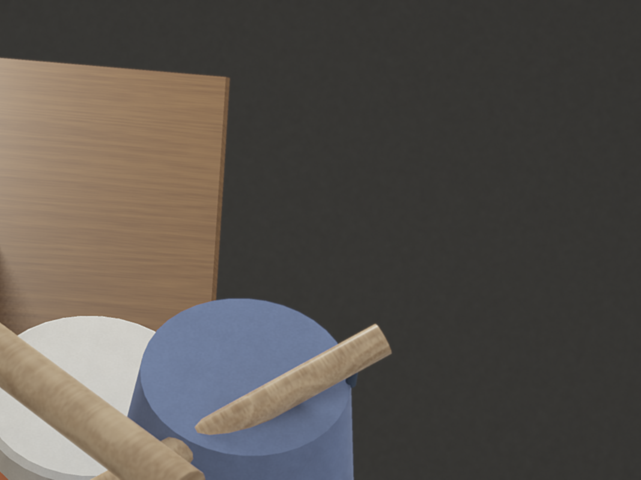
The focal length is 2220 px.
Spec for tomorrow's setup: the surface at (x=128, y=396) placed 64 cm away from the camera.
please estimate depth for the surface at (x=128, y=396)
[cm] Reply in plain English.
Around 72.6cm.
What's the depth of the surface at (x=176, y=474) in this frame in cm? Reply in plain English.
42cm from the camera.
